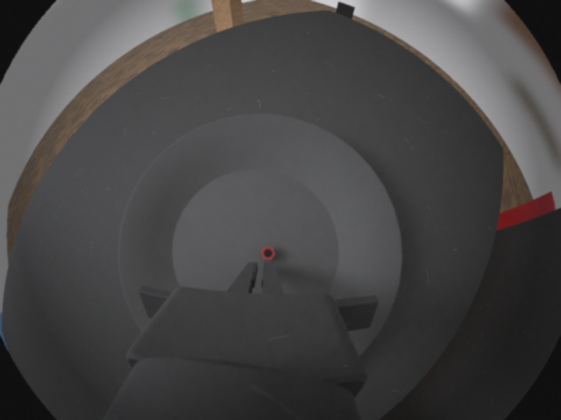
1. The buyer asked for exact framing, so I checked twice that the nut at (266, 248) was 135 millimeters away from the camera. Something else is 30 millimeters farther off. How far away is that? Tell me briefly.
That would be 165 millimeters.
